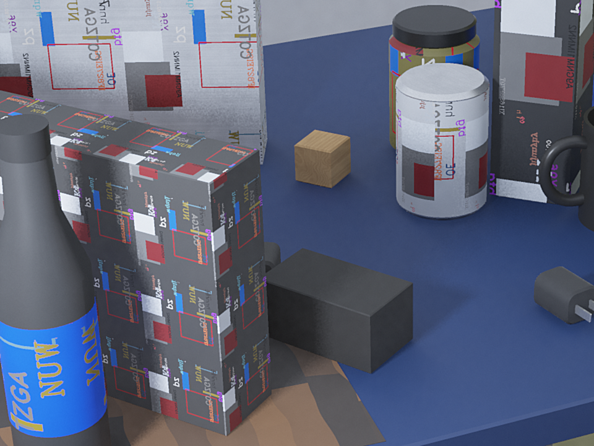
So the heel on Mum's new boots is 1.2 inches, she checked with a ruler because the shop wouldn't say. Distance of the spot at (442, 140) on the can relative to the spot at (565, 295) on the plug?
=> 7.2 inches
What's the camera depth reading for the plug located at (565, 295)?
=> 42.1 inches
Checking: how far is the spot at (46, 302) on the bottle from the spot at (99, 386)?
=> 3.1 inches
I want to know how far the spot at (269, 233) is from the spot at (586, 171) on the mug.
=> 10.1 inches
